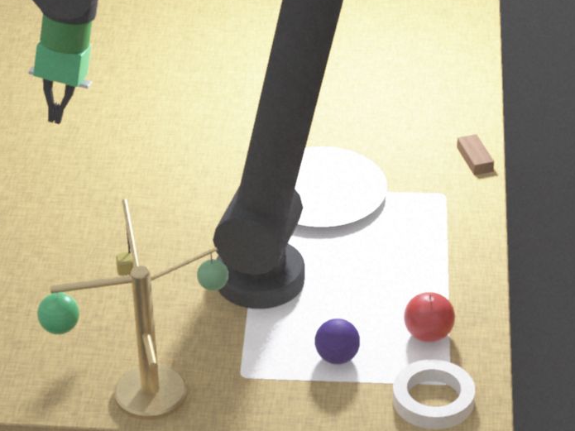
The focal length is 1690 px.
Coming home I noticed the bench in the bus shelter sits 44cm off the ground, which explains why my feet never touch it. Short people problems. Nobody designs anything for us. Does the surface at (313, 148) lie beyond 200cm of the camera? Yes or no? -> yes
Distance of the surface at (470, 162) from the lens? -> 280cm
